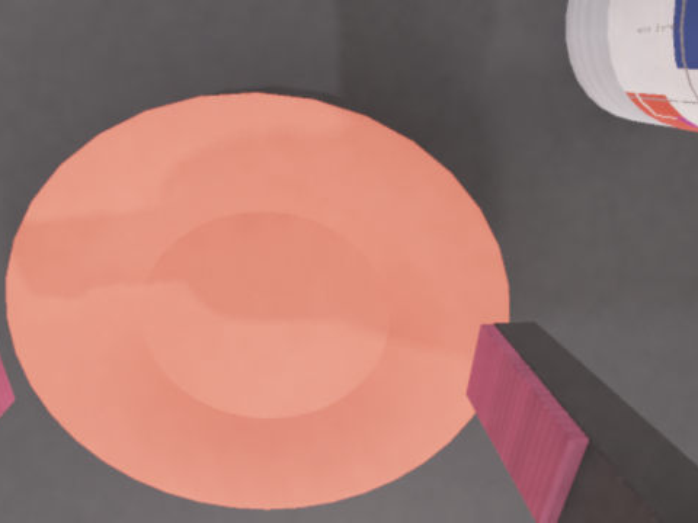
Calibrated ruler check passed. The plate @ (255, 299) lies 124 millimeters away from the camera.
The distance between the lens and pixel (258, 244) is 116 millimeters.
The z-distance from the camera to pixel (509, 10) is 102 millimeters.
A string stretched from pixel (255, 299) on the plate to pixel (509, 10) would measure 101 millimeters.
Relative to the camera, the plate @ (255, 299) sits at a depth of 124 millimeters.
